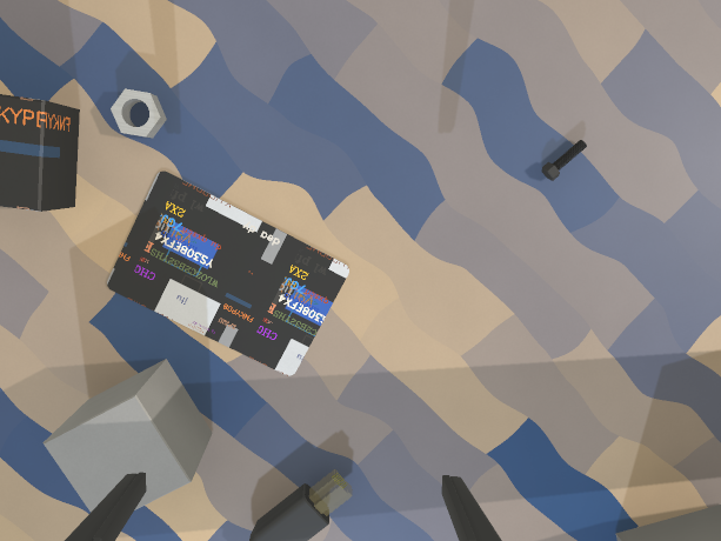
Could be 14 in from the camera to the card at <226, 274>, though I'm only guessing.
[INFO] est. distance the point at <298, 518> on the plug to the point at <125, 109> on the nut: 7 in
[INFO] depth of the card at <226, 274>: 8.6 in
